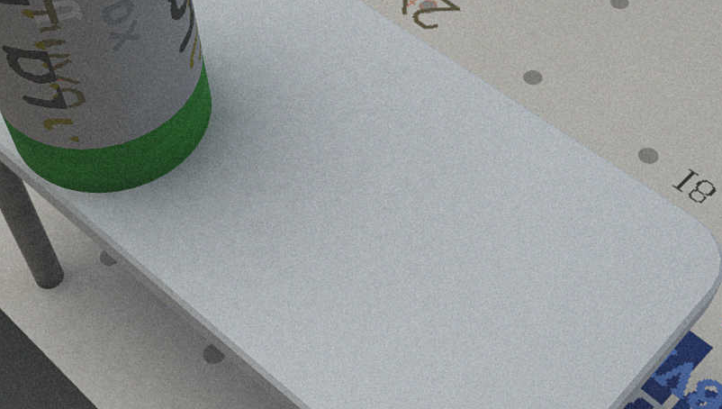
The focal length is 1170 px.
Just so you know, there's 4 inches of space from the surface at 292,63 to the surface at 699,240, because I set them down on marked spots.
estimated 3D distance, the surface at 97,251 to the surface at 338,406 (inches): 7
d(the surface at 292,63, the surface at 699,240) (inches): 4
